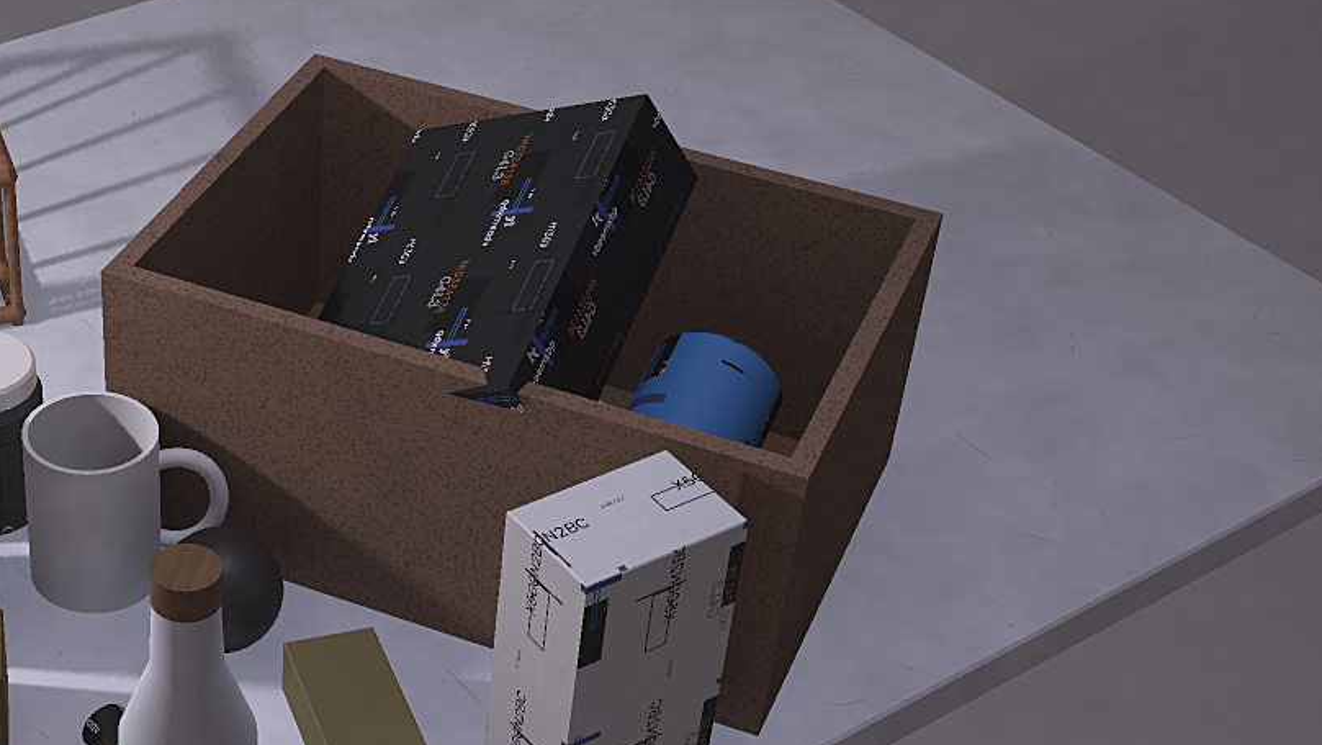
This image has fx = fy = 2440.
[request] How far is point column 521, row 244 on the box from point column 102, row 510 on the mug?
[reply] Roughly 0.8 ft.
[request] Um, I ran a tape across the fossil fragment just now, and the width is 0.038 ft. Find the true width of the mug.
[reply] Roughly 0.4 ft.
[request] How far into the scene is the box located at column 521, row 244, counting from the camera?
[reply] Roughly 4.1 ft.
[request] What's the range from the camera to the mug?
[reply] Roughly 4.2 ft.
